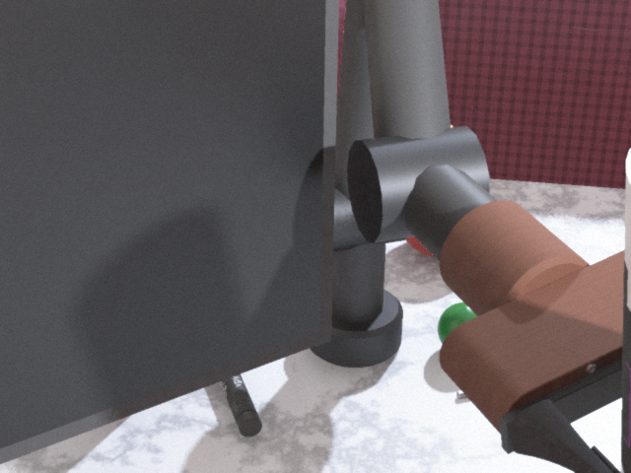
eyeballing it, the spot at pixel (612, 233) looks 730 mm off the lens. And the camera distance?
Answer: ~1133 mm
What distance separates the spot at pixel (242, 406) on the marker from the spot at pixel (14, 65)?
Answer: ~381 mm
